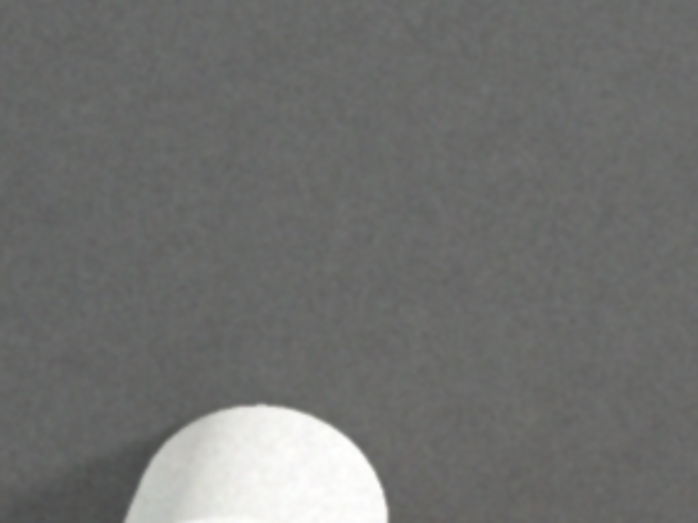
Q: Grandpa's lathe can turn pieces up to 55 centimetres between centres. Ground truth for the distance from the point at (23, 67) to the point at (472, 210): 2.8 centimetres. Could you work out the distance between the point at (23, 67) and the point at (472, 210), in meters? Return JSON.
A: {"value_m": 0.028}
